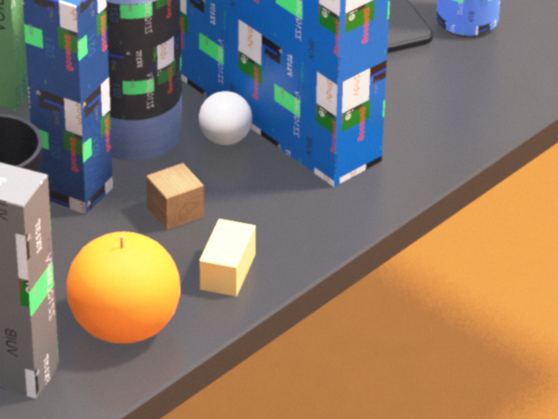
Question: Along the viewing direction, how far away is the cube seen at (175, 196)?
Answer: ~1.89 metres.

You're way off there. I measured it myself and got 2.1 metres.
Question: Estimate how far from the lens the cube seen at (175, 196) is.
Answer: 2.1 metres.

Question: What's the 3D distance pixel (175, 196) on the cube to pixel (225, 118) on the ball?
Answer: ~0.11 metres.

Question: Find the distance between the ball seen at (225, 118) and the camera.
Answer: ~2.18 metres.

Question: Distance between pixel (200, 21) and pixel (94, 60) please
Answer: ~0.19 metres.

